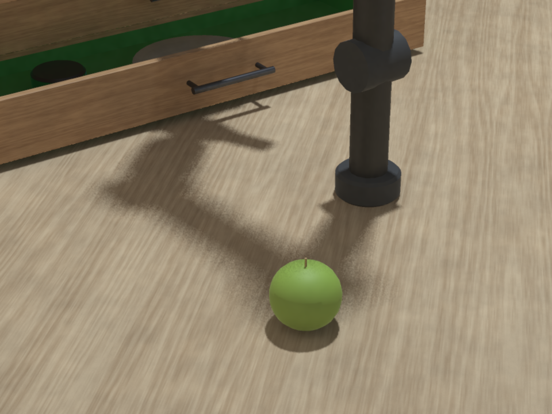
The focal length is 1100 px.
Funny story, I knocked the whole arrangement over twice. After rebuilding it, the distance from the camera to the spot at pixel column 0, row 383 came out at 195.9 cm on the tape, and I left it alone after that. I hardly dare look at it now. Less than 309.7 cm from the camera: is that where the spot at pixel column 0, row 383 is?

yes

